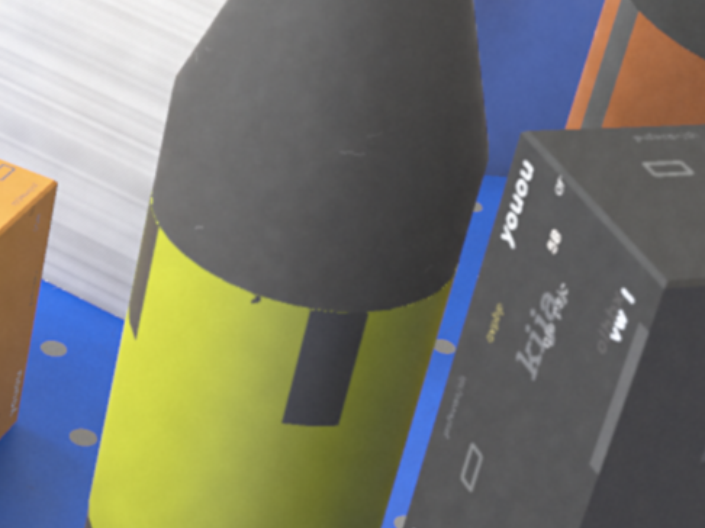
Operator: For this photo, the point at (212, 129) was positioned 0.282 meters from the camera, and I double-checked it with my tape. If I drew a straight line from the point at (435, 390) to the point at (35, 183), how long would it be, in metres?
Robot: 0.105
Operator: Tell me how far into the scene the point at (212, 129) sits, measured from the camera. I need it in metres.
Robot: 0.282
